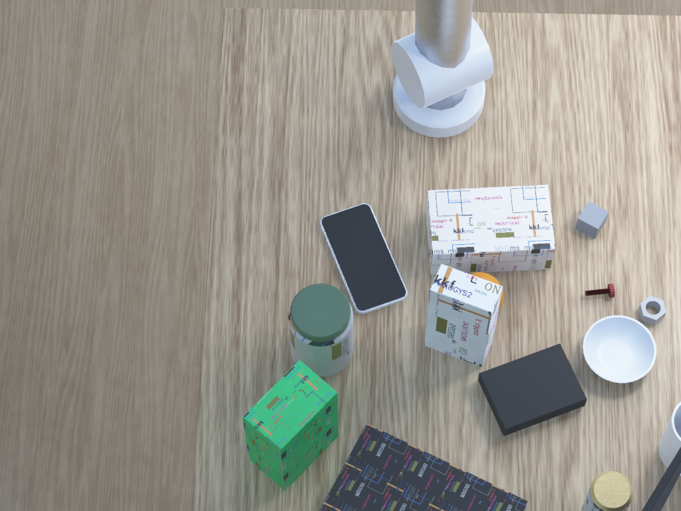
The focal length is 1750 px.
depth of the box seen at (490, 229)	2.39 meters
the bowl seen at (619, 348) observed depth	2.38 meters
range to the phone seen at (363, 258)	2.44 meters
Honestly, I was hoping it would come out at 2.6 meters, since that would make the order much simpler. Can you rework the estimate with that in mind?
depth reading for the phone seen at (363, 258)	2.44 meters
